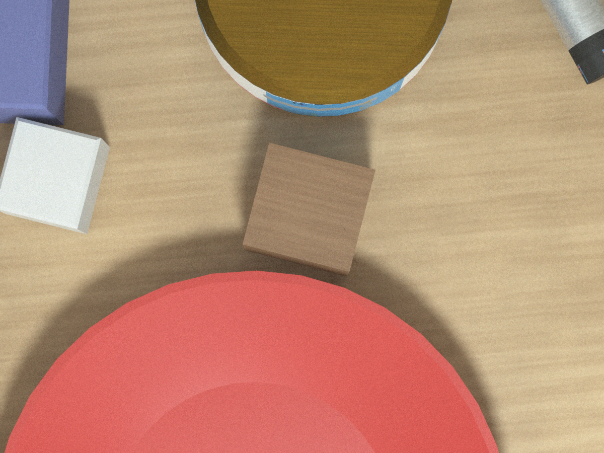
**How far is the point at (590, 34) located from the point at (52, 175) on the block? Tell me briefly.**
About 183mm apart.

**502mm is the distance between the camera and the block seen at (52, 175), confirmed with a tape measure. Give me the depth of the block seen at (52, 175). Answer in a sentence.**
That's 502mm.

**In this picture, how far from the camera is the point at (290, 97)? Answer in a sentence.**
The depth is 498mm.

